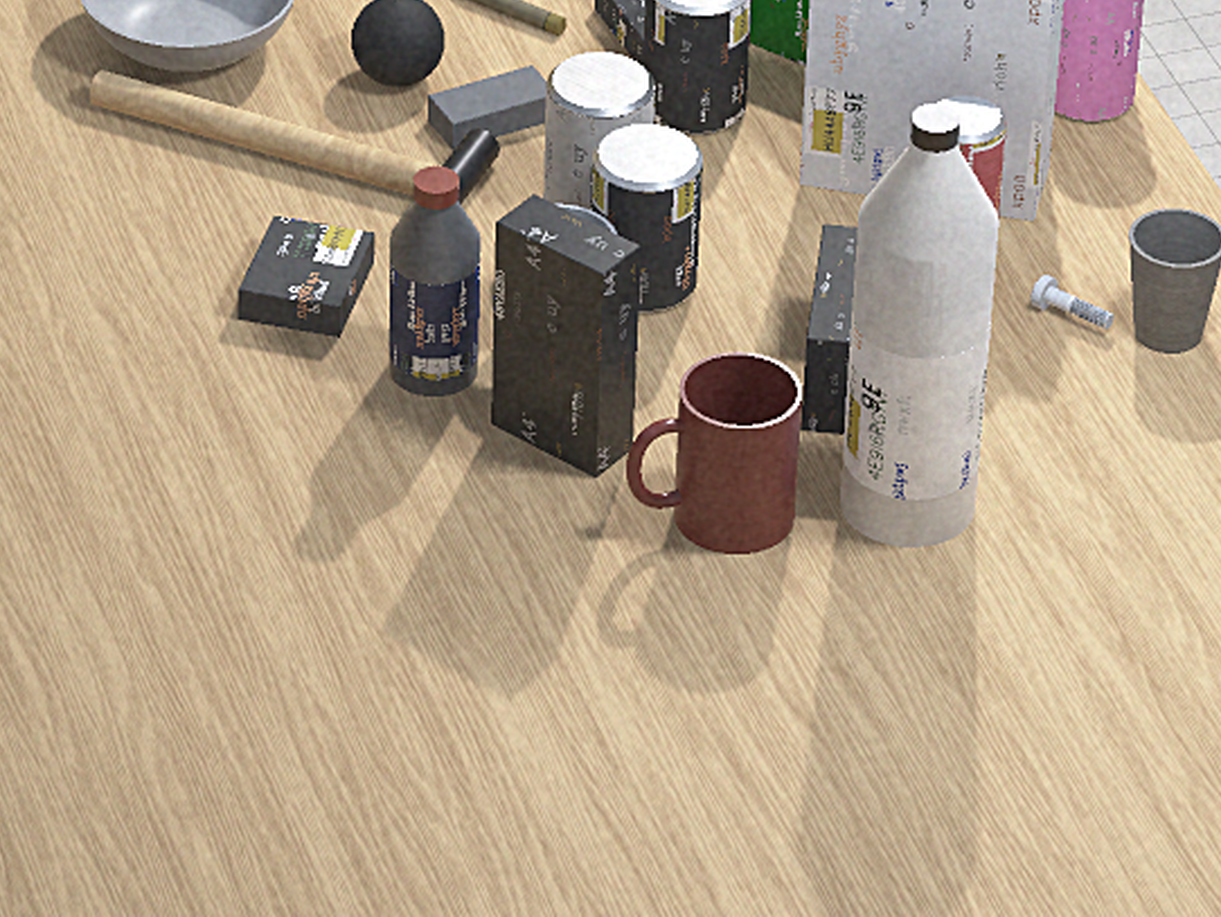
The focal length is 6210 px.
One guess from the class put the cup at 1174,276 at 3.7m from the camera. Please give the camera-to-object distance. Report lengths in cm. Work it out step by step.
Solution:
Physical size ≈ 9.7 cm
Endpoints: (1178, 208), (1178, 352)
Size in the image = 352 − 208 = 144 px
Depth = focal length × physical size ÷ size in the image = 6210 × 9.7 ÷ 144 = 418.3 cm
